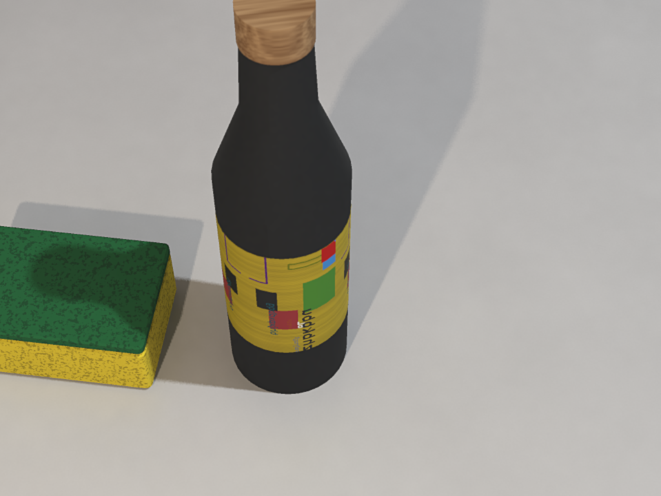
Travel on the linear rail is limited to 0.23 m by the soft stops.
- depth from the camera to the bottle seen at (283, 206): 0.47 m.
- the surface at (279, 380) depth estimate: 0.57 m.
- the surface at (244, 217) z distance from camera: 0.48 m.
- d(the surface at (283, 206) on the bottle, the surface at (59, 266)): 0.17 m.
